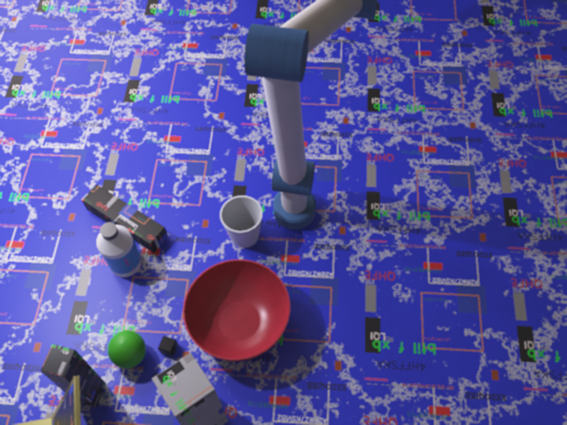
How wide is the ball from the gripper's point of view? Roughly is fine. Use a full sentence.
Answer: The span of the ball from edge to edge is 0.06 m.
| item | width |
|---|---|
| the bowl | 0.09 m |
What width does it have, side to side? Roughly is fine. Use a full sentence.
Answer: The physical width of the bowl comes out to 0.09 m.
